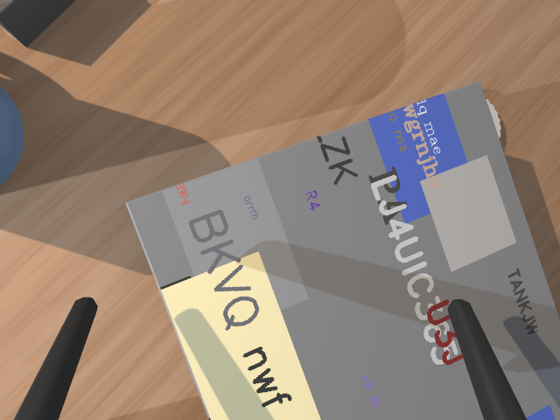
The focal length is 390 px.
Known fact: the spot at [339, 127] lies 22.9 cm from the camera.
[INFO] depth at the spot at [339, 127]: 22.9 cm
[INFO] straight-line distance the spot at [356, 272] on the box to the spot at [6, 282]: 16.9 cm
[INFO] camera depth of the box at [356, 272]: 15.1 cm
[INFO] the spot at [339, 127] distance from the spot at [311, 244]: 10.5 cm
